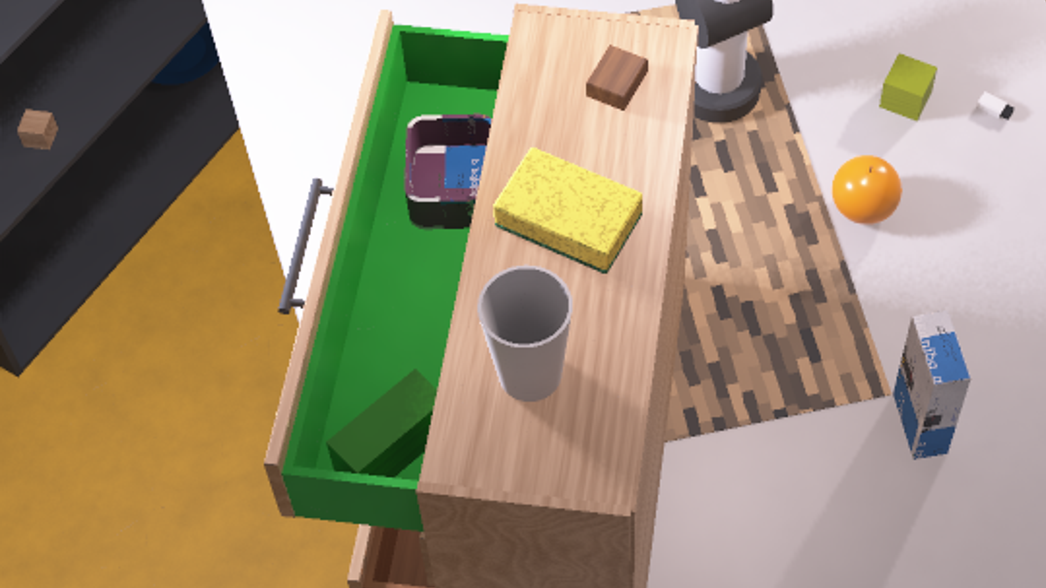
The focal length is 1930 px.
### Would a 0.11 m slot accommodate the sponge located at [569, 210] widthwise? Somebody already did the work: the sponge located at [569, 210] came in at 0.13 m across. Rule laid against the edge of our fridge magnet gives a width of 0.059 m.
no

